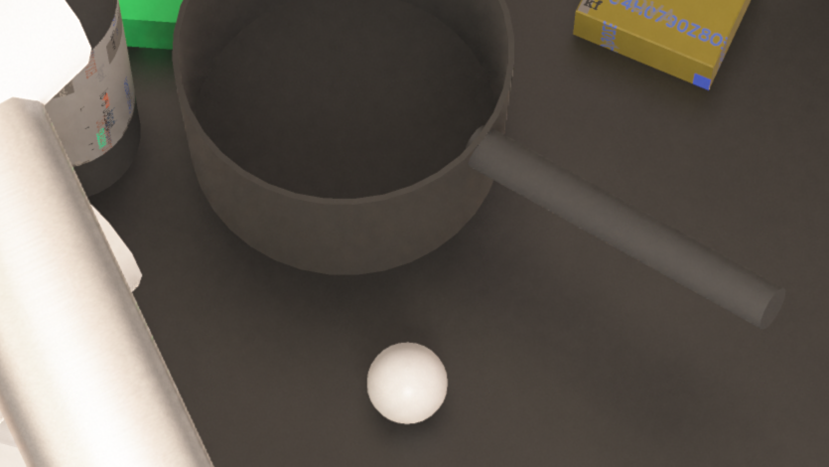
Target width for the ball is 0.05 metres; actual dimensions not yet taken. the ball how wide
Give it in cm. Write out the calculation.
Depth ≈ 147.8 cm
Edges: (379, 411), (435, 354)
Apparent span = √((435 − 379)² + (411 − 354)²) = 80 px
Focal length ≈ 3010 px
Real span = depth × apparent span / focal length = 147.8 × 80 / 3010 = 3.9 cm
